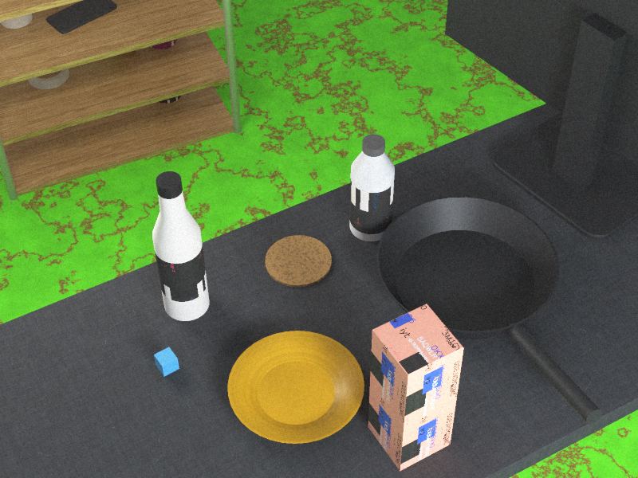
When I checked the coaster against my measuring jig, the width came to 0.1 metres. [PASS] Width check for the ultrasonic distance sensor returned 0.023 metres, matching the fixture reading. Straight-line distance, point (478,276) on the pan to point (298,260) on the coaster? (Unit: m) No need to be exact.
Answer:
0.3 metres
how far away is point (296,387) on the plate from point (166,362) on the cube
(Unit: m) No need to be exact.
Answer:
0.2 metres
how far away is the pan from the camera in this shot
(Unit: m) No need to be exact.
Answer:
1.7 metres
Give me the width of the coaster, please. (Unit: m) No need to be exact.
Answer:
0.1 metres
